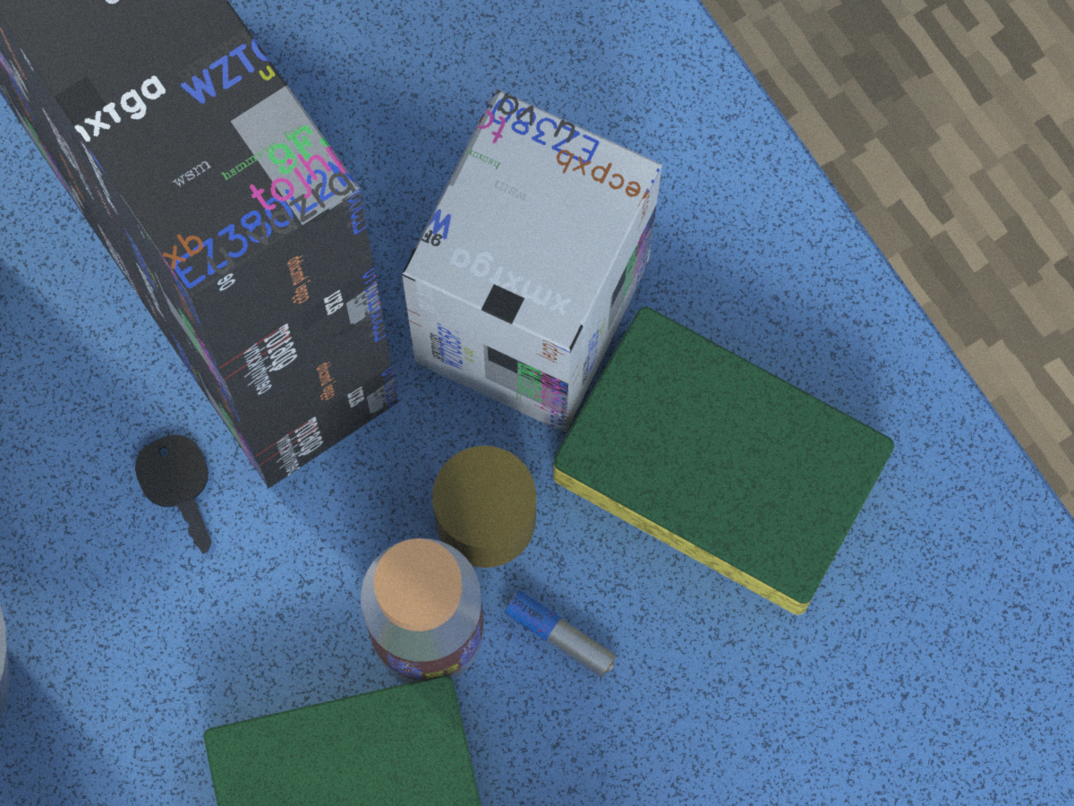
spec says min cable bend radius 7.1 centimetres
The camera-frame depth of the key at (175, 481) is 116.1 centimetres.
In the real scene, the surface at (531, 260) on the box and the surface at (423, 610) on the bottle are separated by 12.5 centimetres, point to point.
